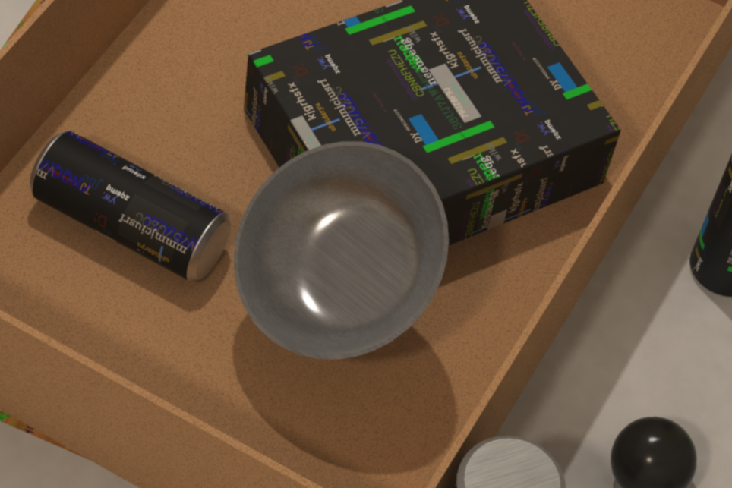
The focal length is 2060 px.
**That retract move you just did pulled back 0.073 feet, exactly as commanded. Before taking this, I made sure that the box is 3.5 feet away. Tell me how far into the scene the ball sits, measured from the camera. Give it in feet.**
3.2 feet.

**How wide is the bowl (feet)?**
0.4 feet.

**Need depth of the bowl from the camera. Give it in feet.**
3.3 feet.

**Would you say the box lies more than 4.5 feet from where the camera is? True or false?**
False.

